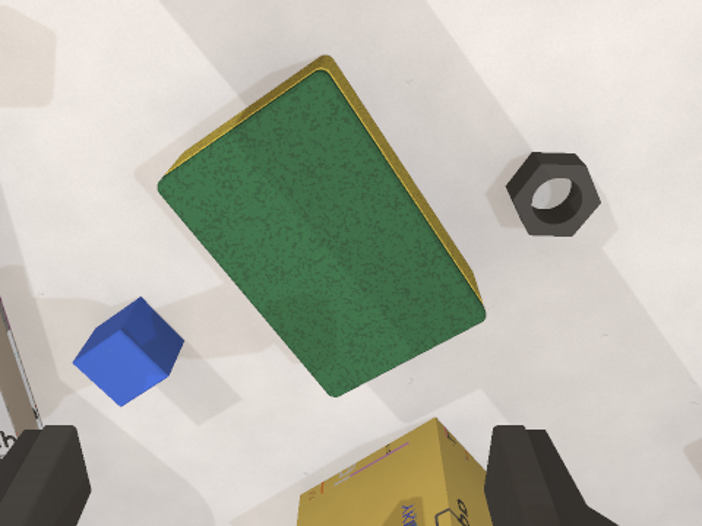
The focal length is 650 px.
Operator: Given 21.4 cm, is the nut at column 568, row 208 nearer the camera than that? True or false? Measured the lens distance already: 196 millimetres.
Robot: true
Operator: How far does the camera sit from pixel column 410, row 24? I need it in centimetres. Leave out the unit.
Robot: 17.9
